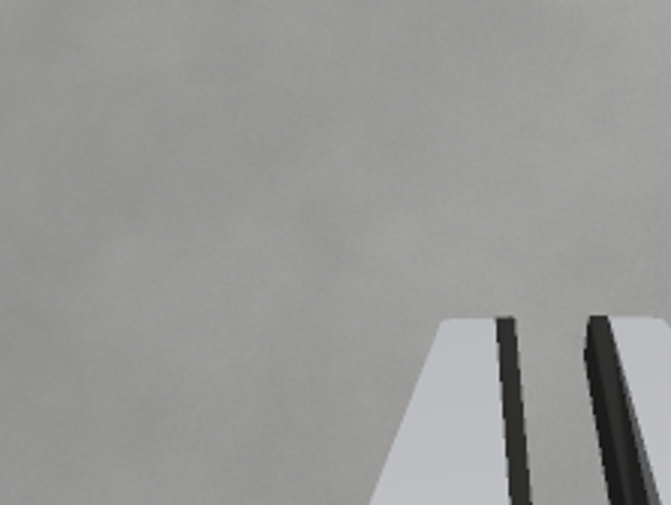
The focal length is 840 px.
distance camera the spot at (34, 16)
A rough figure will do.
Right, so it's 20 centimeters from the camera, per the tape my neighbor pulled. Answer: 20 centimeters.
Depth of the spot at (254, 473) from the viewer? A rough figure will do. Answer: 17 centimeters.
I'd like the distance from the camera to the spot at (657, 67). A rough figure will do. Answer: 15 centimeters.
